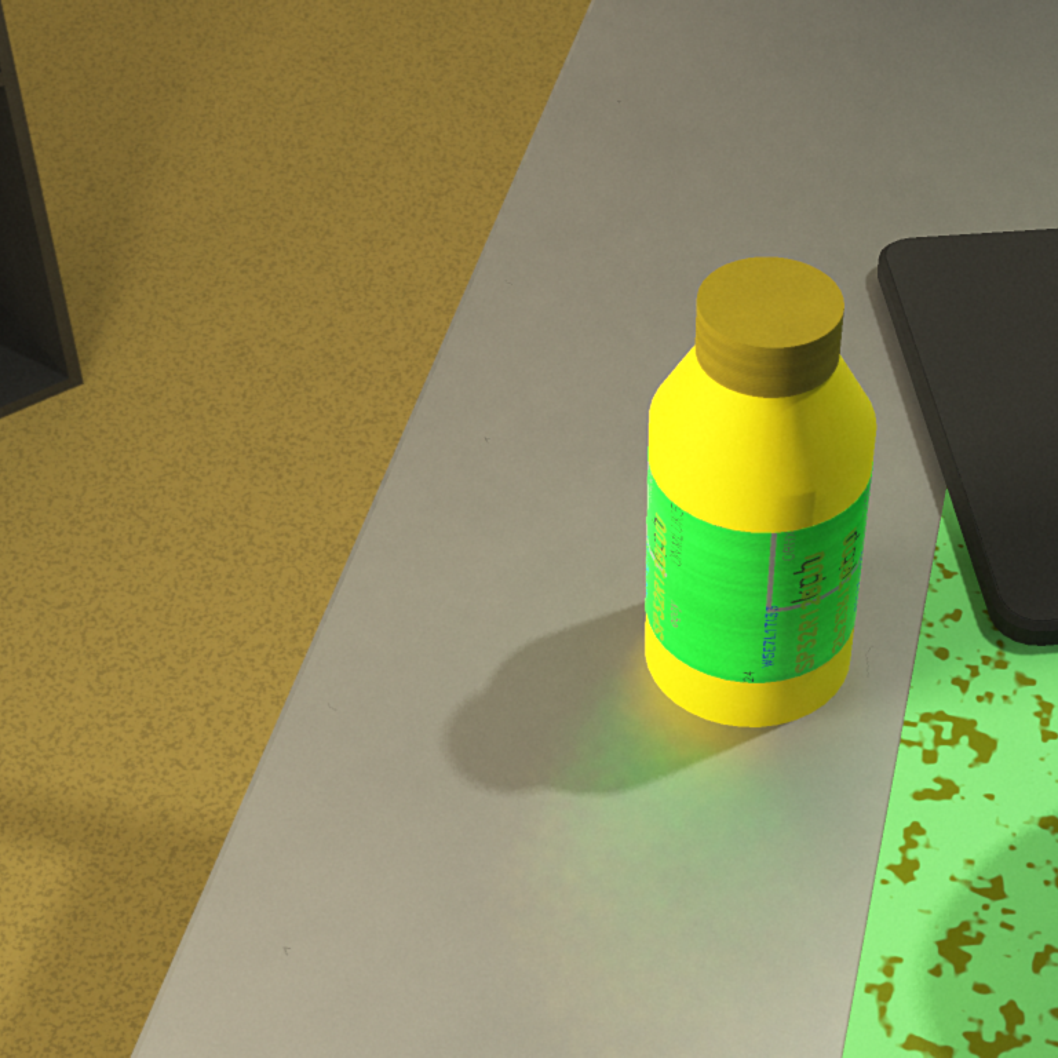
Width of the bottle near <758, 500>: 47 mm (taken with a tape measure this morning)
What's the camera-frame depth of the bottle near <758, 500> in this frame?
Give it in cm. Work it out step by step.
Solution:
True size ≈ 4.7 cm (given)
Edge pixels: (648, 488), (868, 495)
Size in the image = √((868 − 648)² + (495 − 488)²) = 220 px
Focal length ≈ 2190 px
Depth = focal length × true size ÷ size in the image = 2190 × 4.7 ÷ 220 = 46.8 cm
